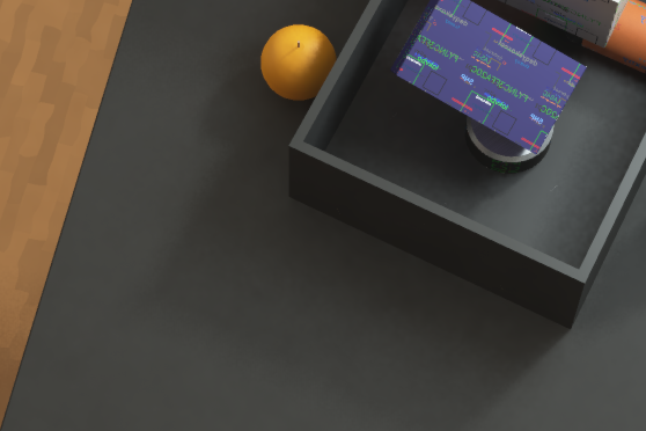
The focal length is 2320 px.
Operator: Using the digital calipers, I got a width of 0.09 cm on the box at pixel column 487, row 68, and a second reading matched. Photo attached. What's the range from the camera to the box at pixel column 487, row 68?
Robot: The camera is 2.19 m from the box at pixel column 487, row 68.
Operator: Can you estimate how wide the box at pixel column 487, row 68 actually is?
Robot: I think there's been a mix-up: it looks like 0.09 m, not 0.09 cm.
